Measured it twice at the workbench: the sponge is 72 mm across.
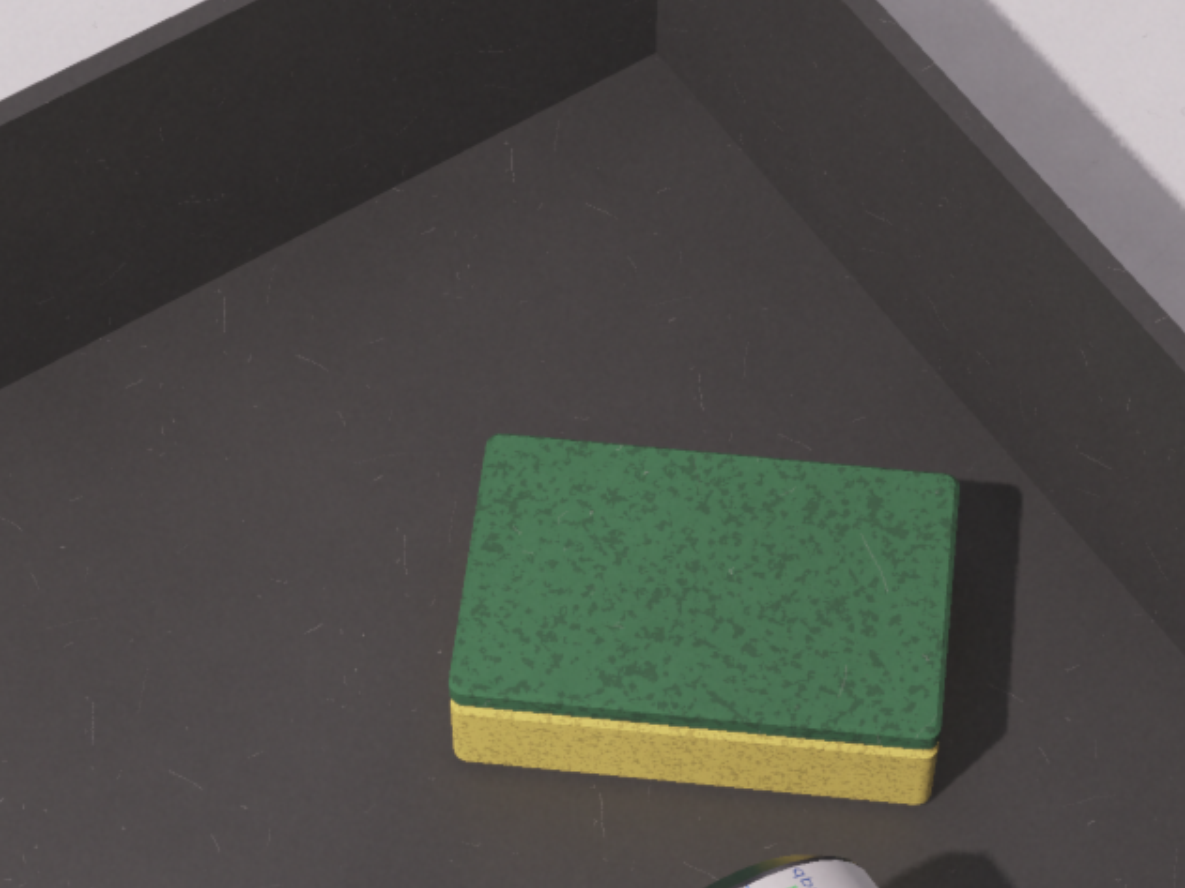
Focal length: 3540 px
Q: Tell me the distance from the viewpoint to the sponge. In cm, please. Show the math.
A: Physical size = 7.2 cm, as given
Edge pixels: (687, 781), (718, 454)
Apparent size = sqrt((718 - 687)^2 + (781 - 454)^2) = 328 px
Distance from the camera = focal length * physical size / apparent size = 3540 * 7.2 / 328 = 77.7 cm
